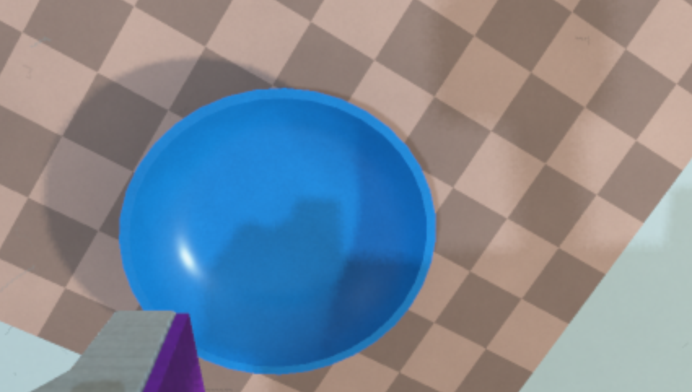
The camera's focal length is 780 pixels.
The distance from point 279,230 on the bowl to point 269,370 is 1.8 inches.
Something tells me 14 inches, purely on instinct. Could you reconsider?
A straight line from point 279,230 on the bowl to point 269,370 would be 1.8 inches long.
